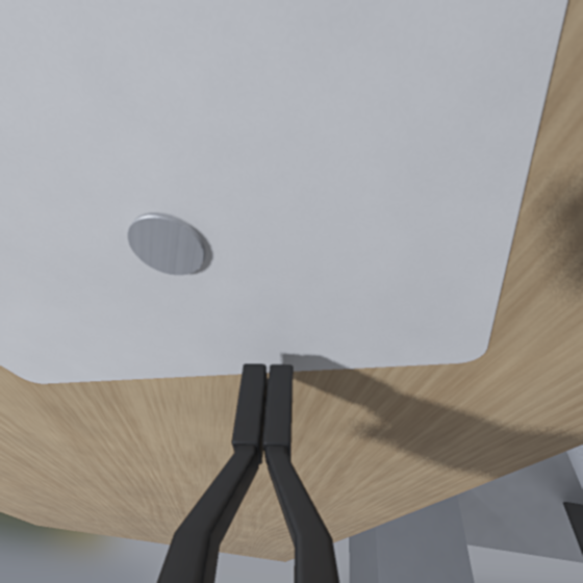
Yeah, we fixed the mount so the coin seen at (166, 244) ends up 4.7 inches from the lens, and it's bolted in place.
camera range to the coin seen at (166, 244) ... 4.7 inches
